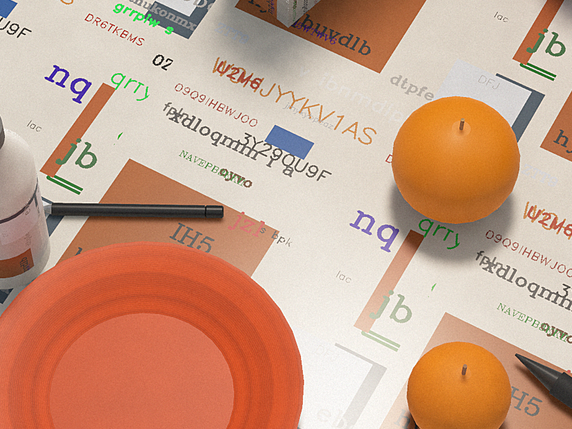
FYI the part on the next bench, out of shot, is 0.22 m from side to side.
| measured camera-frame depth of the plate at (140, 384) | 1.17 m |
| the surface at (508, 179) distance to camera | 1.19 m |
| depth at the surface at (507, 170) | 1.19 m |
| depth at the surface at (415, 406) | 1.13 m |
